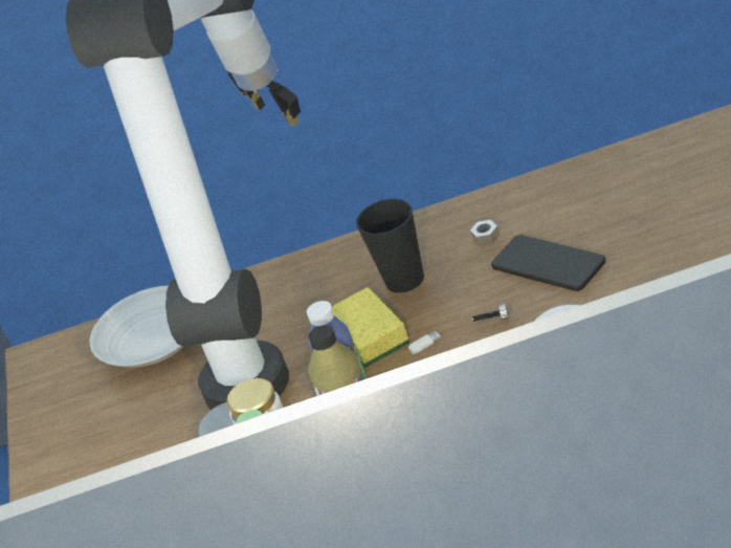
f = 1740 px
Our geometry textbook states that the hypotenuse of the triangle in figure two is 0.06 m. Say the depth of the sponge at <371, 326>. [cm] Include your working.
True span ~ 6.0 cm
Edges: (351, 335), (392, 313)
Apparent span = sqrt((392 - 351)**2 + (335 - 313)**2) = 47 px
Depth = focal length * true span / apparent span = 1740 * 6.0 / 47 = 222.1 cm
